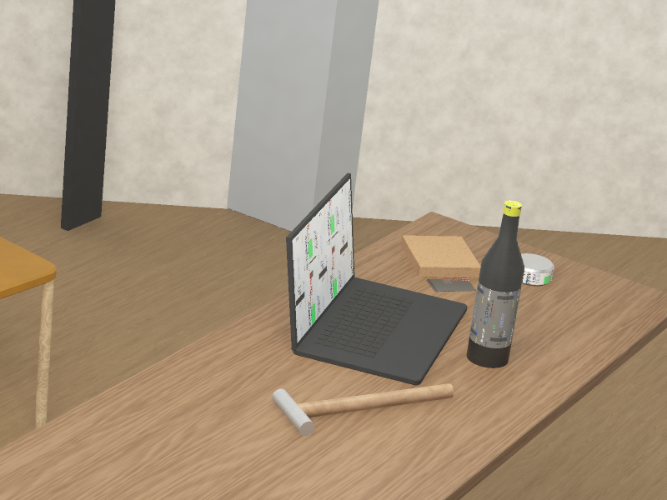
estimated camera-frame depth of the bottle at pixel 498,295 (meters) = 3.13
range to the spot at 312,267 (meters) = 3.19
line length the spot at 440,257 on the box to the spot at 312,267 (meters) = 0.43
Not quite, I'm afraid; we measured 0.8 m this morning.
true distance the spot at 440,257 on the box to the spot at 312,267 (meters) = 0.8
